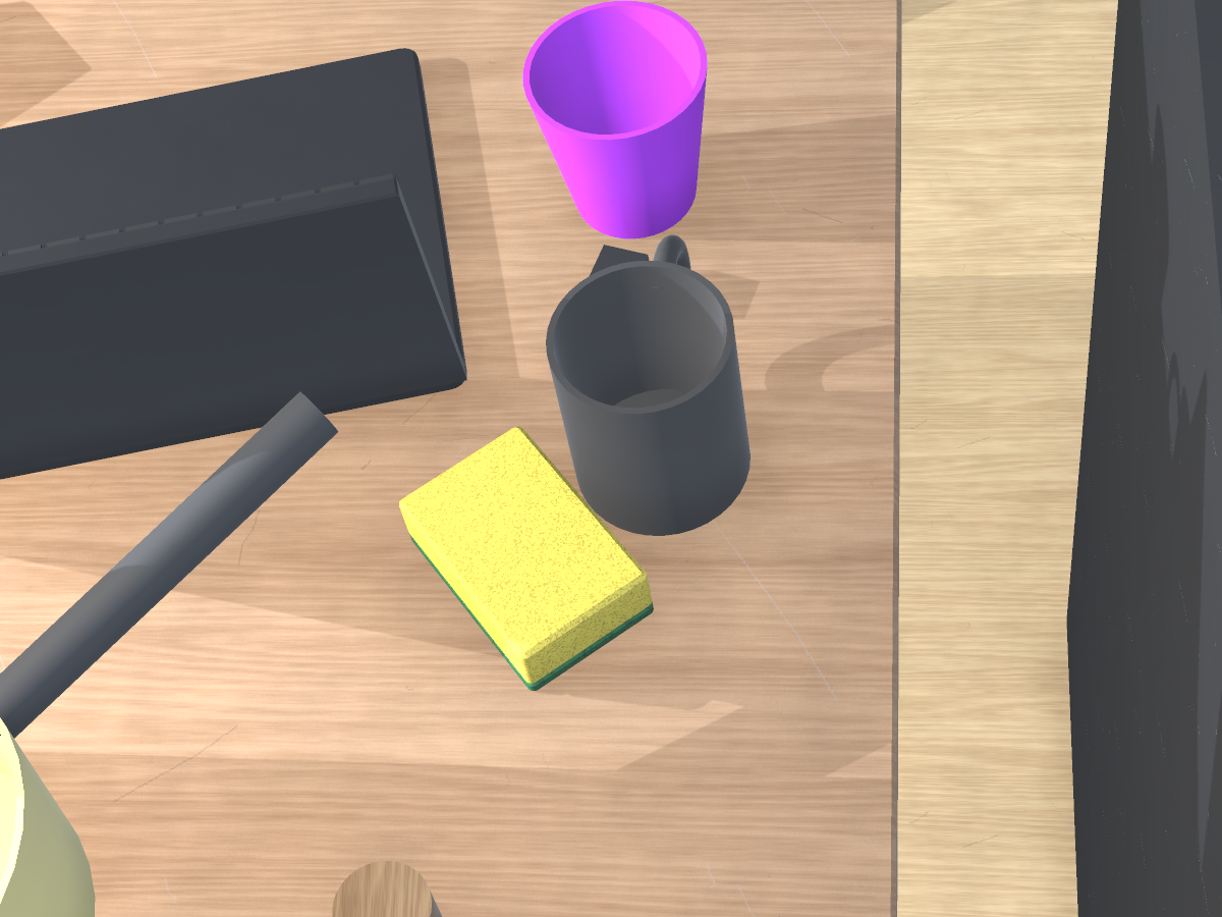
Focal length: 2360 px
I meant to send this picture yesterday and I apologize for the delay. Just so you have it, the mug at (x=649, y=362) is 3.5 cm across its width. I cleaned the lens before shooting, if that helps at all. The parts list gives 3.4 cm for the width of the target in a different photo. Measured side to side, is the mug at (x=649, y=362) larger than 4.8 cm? no
